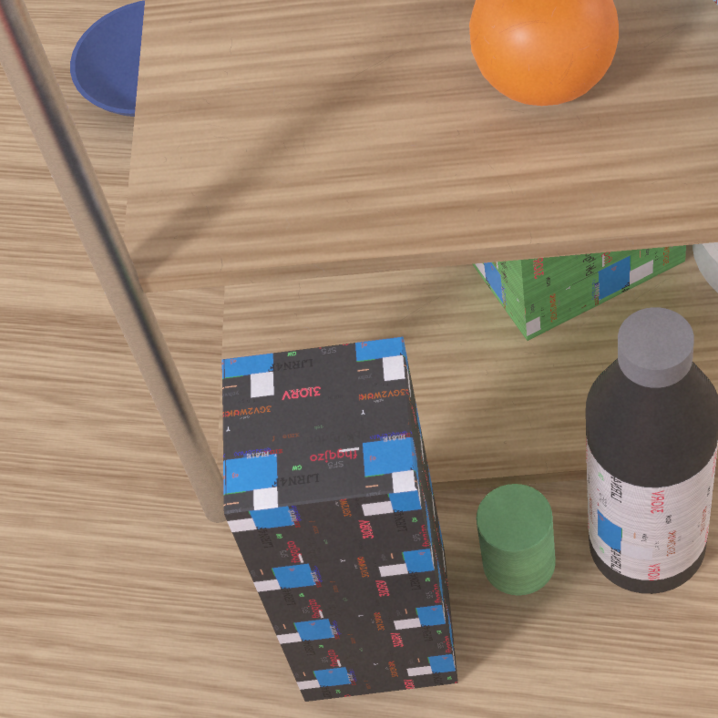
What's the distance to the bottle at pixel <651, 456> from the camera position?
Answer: It's 0.646 metres away.
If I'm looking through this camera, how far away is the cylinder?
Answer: 0.718 metres, roughly.
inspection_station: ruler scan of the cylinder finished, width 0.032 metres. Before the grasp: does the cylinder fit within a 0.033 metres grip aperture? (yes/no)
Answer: Yes
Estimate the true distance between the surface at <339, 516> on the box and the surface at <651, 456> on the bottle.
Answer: It comes to 0.131 metres.
